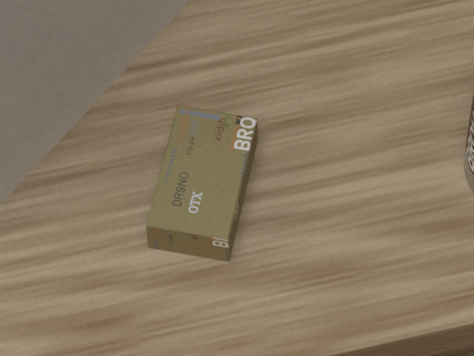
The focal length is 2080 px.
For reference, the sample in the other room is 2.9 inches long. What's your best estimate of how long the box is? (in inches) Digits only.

2.9

